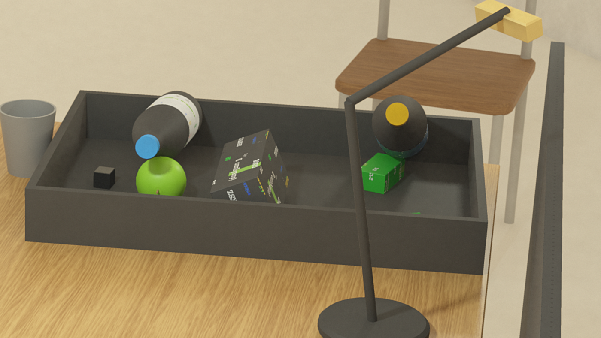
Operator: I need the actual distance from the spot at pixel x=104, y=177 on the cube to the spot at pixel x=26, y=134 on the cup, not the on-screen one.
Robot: The distance is about 0.13 m.
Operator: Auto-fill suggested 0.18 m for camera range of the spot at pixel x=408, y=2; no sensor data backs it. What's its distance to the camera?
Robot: I'd estimate 6.75 m.
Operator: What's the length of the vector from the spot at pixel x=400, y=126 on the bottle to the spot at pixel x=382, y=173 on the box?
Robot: Around 0.18 m, point to point.
